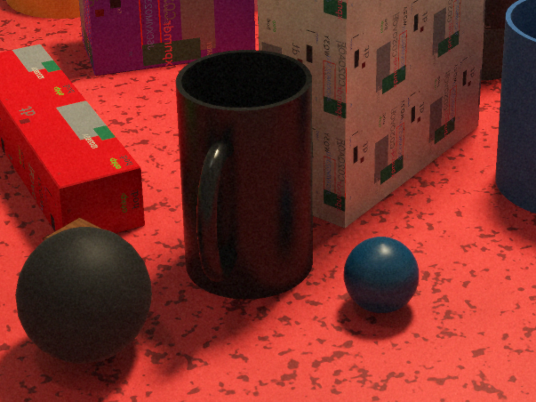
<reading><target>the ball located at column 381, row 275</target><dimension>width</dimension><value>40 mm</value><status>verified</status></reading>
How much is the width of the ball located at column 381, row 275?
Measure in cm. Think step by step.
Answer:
Real size = 4.0 cm (from the question)
Answer: 4.0 cm
